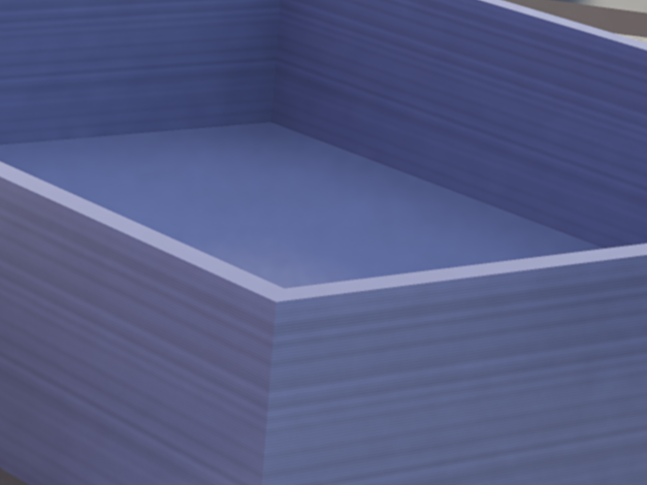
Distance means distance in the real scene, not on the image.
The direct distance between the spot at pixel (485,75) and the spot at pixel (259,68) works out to 79mm.
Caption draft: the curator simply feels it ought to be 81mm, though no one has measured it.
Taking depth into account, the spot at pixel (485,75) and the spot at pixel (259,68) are 79mm apart.
